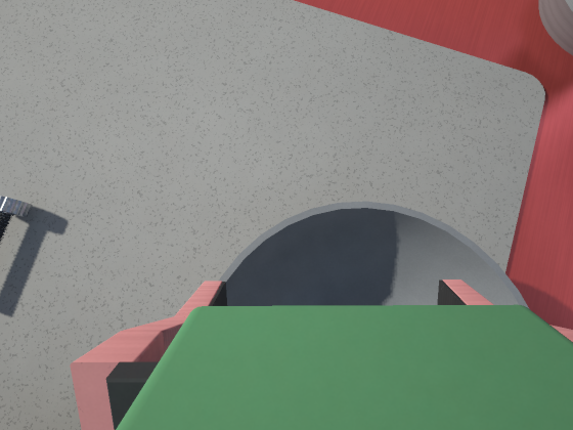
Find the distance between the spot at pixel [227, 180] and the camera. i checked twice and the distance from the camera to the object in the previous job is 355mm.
197mm
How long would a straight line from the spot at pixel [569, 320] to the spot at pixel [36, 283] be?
294mm
